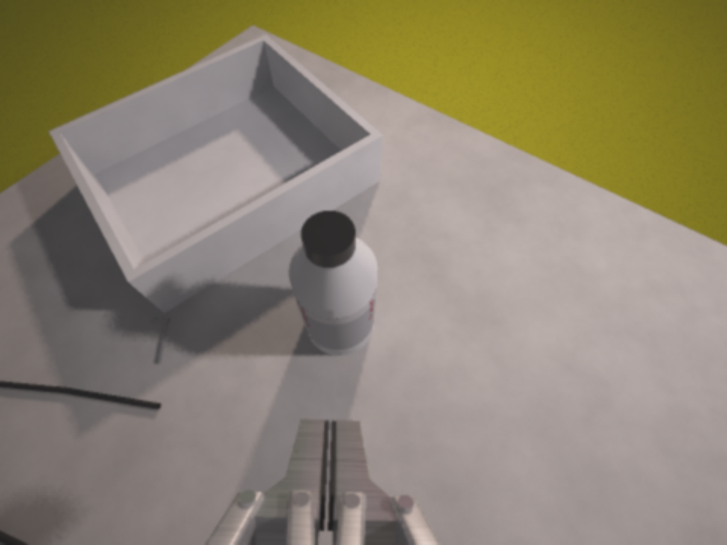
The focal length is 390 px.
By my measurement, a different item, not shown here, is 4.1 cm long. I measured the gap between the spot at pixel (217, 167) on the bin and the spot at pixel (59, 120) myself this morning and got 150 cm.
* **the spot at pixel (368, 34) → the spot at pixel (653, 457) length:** 181.7 cm.
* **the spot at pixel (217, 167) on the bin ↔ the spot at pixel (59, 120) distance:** 150 cm.
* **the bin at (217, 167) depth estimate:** 41.3 cm.
